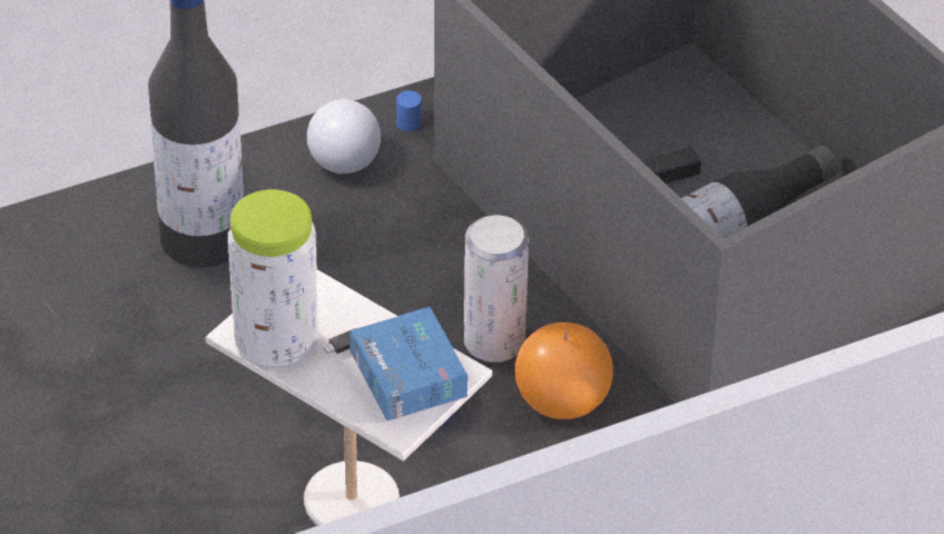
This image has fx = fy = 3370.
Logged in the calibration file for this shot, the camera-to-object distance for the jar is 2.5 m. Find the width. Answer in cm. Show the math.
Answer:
Distance = 250.0 cm (from the question)
Edges: (230, 279), (316, 276)
Size in pixels = sqrt((316 - 230)^2 + (279 - 276)^2) = 86 px
Real size = distance * size in pixels / focal length = 250.0 * 86 / 3370 = 6.4 cm
